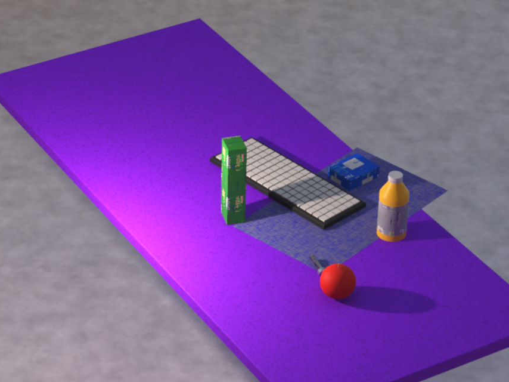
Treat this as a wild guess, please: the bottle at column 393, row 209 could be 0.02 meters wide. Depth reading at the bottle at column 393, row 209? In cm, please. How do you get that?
Actual size: about 6.1 cm
Opposite edges: (378, 205), (407, 207)
Size in the image = sqrt((407 - 378)^2 + (207 - 205)^2) = 29 px
Focal length: about 2000 px
Depth = focal length * actual size / size in the image = 2000 * 6.1 / 29 = 420.7 cm
